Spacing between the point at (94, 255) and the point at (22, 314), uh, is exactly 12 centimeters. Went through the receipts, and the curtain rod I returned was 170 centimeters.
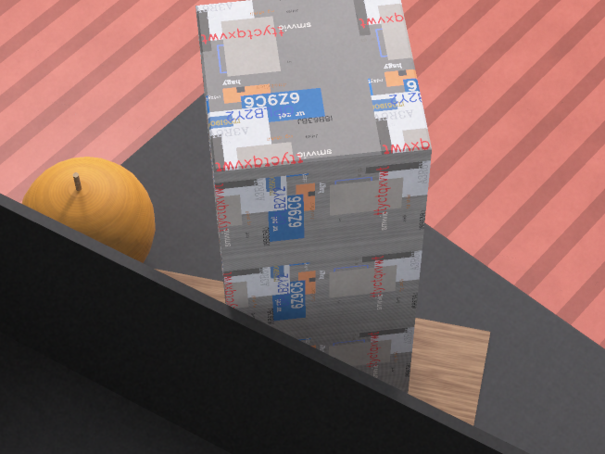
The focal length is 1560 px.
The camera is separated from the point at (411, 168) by 62 centimeters.
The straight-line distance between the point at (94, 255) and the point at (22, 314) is 12 centimeters.
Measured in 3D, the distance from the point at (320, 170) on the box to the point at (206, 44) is 8 centimeters.
